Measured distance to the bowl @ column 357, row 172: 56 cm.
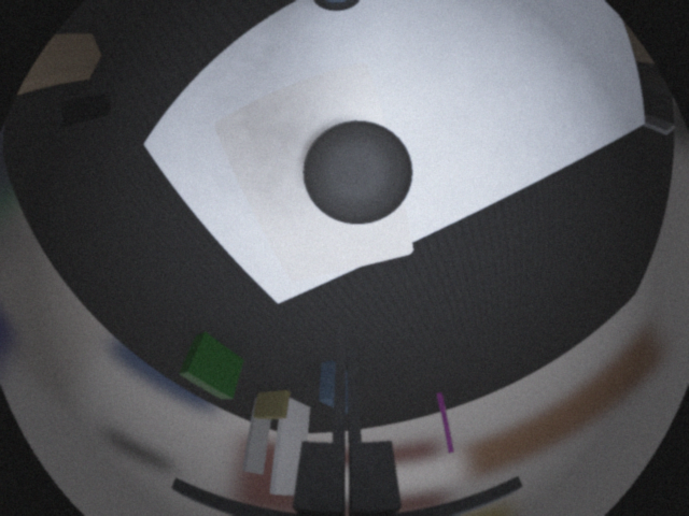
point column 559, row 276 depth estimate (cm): 192
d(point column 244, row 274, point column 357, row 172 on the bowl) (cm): 164
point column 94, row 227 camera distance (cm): 152
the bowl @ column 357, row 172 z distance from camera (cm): 56
